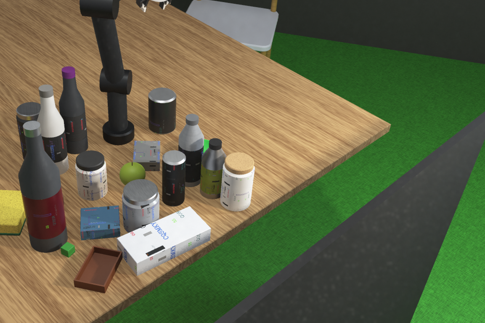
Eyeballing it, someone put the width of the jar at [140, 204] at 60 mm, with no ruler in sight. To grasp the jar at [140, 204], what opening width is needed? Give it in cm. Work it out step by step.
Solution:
Distance ~ 127.3 cm
Edges: (122, 206), (159, 206)
Apparent span = 159 - 122 = 37 px
Focal length ~ 590 px
Actual span = distance * apparent span / focal length = 127.3 * 37 / 590 = 8.0 cm
